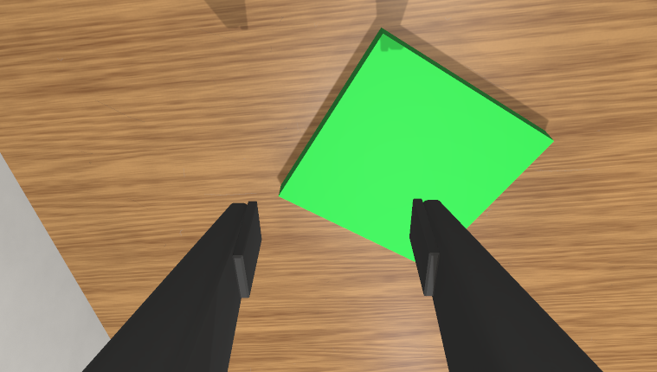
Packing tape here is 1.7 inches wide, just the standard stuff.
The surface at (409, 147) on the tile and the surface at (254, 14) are 3.1 inches apart.
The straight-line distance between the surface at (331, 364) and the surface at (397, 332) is 2 inches.
